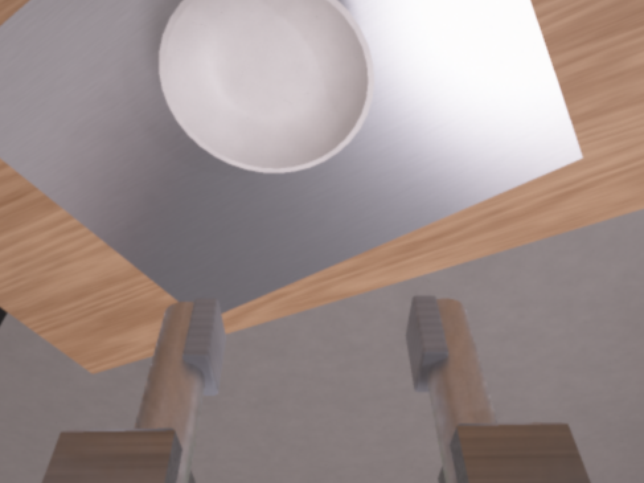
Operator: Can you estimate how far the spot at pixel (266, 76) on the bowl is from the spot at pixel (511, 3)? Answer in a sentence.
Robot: The segment joining the spot at pixel (266, 76) on the bowl and the spot at pixel (511, 3) has a length of 5 inches.
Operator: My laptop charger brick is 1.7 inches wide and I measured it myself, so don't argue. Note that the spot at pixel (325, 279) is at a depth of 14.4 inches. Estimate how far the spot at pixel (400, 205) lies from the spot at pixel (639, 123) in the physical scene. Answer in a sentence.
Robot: Measured point to point, the spot at pixel (639, 123) and the spot at pixel (400, 205) are 5.4 inches apart.
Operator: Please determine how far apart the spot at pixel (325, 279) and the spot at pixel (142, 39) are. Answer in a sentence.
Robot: A string stretched from the spot at pixel (325, 279) to the spot at pixel (142, 39) would measure 7.5 inches.
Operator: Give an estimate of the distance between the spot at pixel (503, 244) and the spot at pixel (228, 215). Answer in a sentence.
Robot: Measured in 3D, the distance from the spot at pixel (503, 244) to the spot at pixel (228, 215) is 7.1 inches.
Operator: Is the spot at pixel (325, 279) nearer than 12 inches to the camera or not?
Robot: No.
